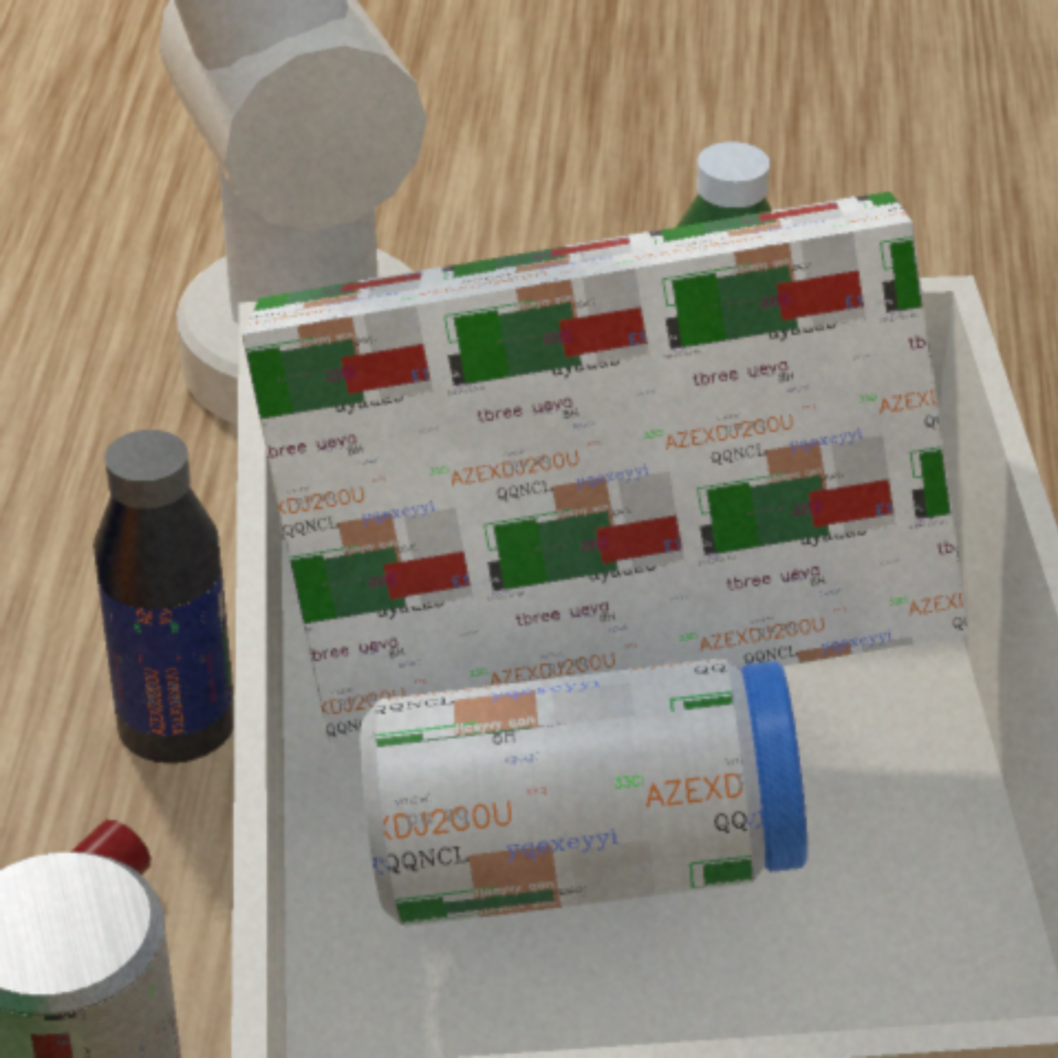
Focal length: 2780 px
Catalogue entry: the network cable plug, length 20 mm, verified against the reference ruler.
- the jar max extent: 147 mm
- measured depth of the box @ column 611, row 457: 1005 mm
